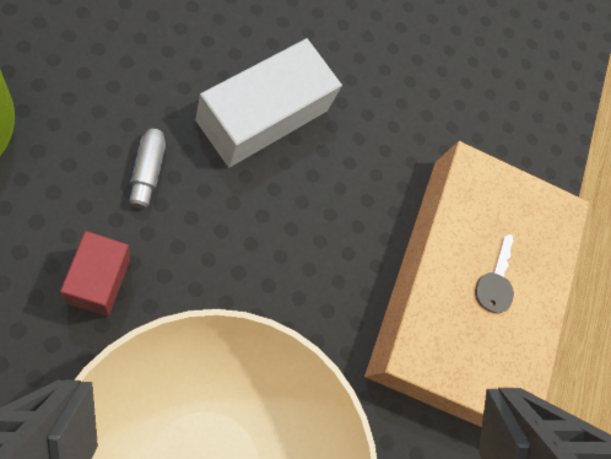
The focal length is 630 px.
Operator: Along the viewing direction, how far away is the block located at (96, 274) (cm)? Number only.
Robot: 35.7
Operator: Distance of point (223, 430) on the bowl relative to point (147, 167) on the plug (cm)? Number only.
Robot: 17.1
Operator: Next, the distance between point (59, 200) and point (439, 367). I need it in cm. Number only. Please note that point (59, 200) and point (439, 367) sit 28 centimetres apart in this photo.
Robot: 28
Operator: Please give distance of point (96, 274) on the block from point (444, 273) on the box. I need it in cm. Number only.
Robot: 23
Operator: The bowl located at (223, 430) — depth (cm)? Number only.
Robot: 41
